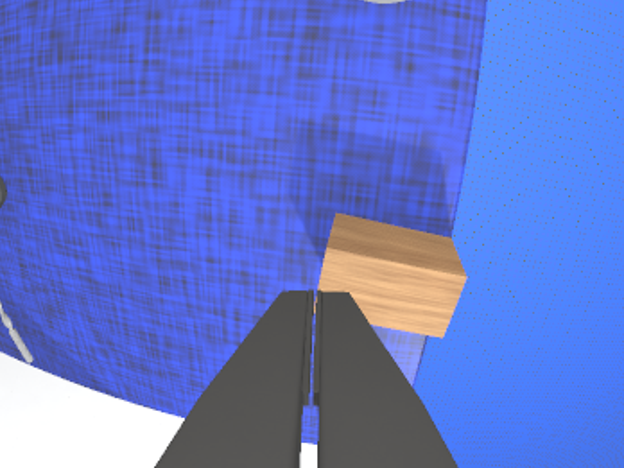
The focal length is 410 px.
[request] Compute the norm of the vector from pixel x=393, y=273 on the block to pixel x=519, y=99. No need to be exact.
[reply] 70 centimetres.
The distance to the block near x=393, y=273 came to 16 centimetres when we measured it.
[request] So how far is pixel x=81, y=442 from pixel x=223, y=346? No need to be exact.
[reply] 31 centimetres.
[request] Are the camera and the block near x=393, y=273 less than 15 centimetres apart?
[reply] No.
